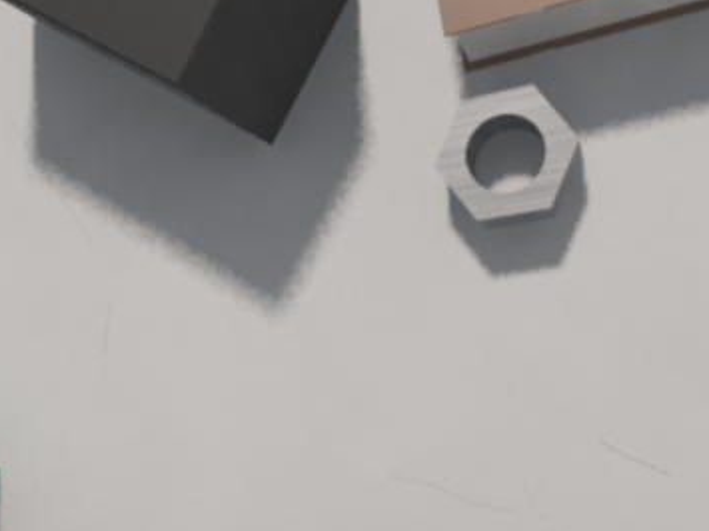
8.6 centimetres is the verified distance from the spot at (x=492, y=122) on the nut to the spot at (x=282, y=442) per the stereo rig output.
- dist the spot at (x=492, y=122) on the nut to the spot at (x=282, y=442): 8.6 centimetres
